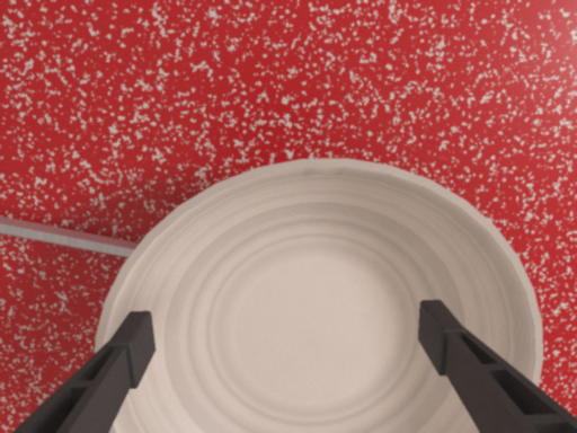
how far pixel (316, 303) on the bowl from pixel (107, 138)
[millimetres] About 116 mm.
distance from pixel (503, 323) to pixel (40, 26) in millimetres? About 220 mm.
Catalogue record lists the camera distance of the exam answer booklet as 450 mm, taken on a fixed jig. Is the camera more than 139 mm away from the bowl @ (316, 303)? Yes.
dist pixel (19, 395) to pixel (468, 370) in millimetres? About 214 mm.
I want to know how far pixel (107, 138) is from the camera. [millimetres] About 179 mm.
